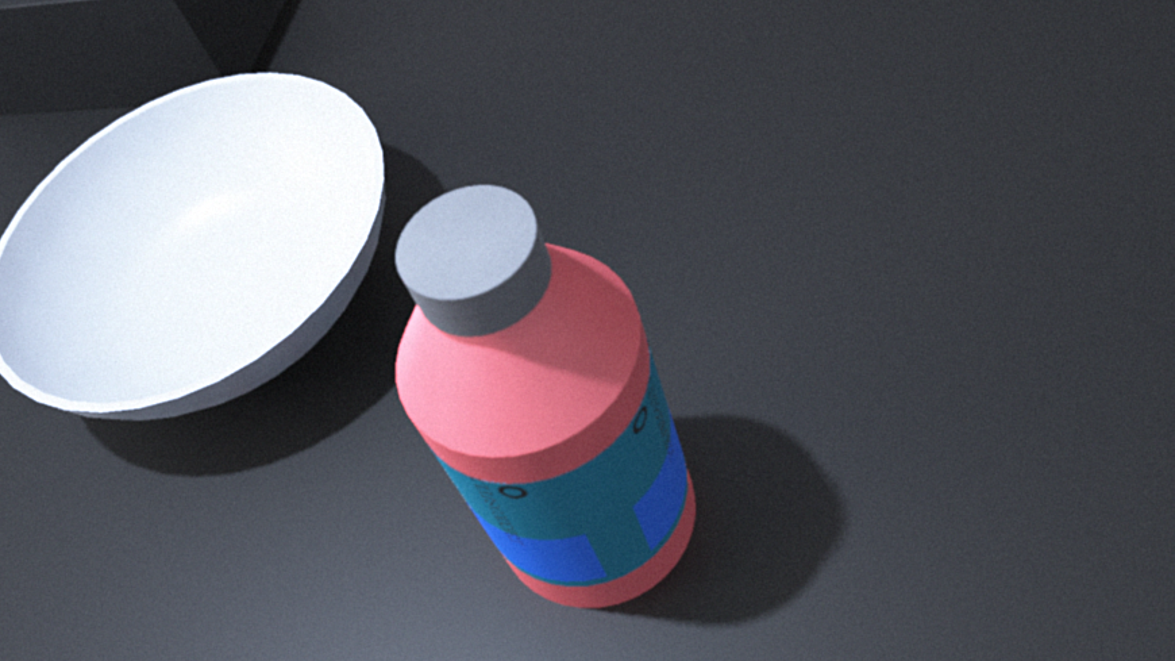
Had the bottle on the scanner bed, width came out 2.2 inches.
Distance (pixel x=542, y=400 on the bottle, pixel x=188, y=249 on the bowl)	9.7 inches
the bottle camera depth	9.2 inches
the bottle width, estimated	2.2 inches
